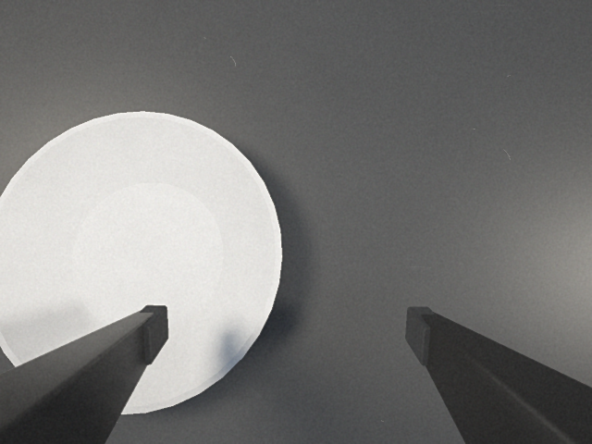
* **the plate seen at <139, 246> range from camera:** 193 mm.
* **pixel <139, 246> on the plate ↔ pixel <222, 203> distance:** 49 mm.
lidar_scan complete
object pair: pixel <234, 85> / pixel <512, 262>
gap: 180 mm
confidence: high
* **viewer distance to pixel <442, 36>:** 215 mm.
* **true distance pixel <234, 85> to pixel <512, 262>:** 180 mm.
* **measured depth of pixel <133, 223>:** 197 mm.
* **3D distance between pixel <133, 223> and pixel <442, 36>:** 203 mm.
